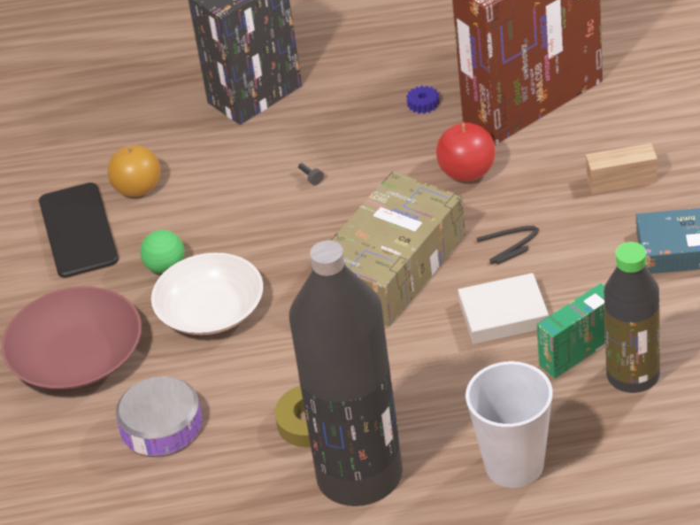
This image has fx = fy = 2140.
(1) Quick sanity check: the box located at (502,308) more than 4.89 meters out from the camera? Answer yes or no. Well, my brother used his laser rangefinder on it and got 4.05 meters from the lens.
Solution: no
